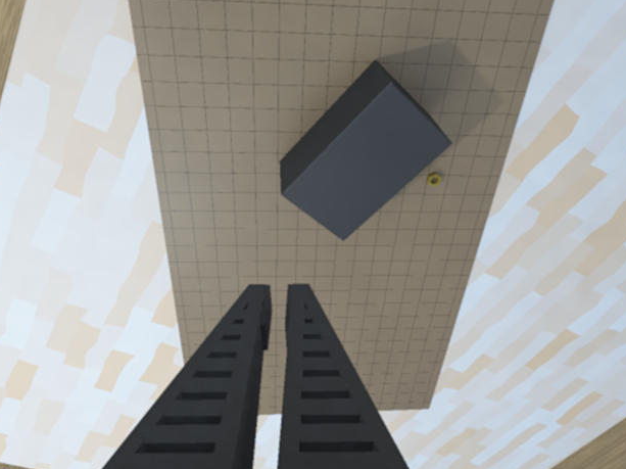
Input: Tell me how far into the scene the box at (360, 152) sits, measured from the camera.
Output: The box at (360, 152) has a depth from the camera of 29.9 cm.
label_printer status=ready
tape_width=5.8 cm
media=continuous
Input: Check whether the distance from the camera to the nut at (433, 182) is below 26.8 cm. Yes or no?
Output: no
